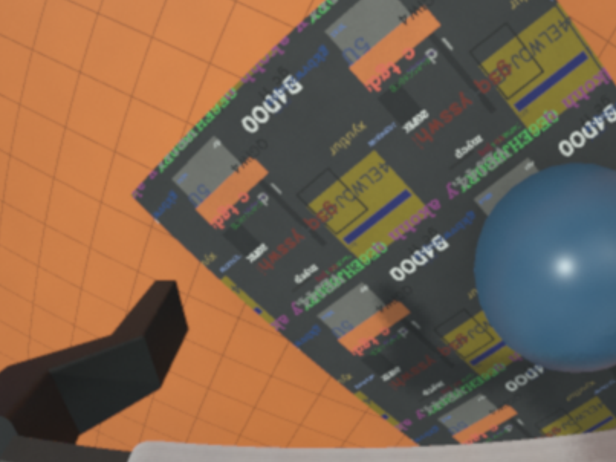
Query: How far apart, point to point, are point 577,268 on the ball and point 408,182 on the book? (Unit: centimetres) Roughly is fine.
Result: 6 cm
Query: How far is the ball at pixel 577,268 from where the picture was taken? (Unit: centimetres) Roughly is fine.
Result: 11 cm
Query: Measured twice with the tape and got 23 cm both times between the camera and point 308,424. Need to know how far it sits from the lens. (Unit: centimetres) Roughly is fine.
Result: 23 cm
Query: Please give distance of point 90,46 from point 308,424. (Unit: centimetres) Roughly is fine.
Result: 17 cm
